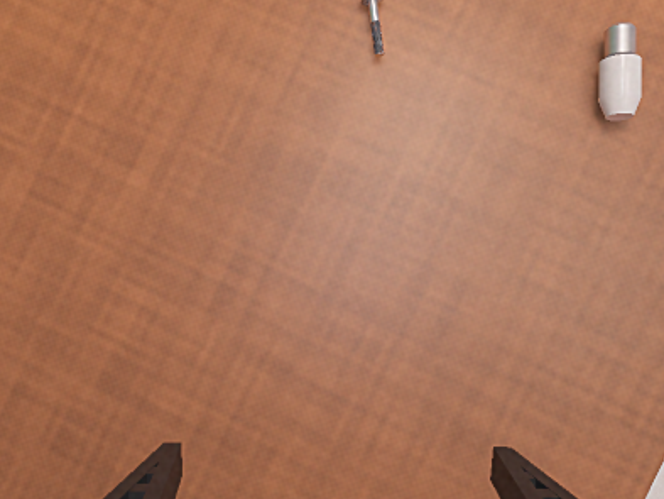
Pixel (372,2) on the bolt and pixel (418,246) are 10 cm apart.
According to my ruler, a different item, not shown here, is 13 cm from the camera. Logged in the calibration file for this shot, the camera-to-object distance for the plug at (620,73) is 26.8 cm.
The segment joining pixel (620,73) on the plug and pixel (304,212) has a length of 12.5 cm.
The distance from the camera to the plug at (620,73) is 26.8 cm.
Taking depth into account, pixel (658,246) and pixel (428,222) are 8.6 cm apart.
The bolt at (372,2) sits 28.3 cm from the camera.
